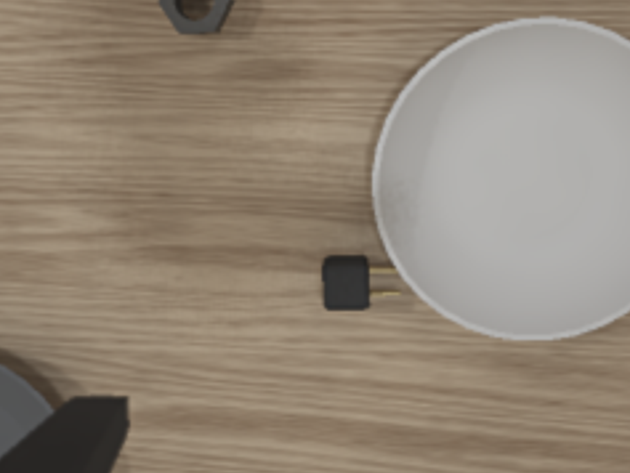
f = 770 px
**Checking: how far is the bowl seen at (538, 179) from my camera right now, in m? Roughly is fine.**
0.4 meters.

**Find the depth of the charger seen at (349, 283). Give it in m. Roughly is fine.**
0.4 meters.

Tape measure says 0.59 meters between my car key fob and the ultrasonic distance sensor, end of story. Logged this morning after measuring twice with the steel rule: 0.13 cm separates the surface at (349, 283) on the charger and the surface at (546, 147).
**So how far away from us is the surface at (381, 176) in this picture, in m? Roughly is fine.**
0.38 meters.

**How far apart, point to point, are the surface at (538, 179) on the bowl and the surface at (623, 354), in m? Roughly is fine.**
0.11 meters.

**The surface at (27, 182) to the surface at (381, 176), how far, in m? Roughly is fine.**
0.2 meters.

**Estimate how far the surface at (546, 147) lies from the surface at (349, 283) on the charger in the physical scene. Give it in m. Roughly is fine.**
About 0.13 meters, going by the photo. Is 0.13 cm a typo?

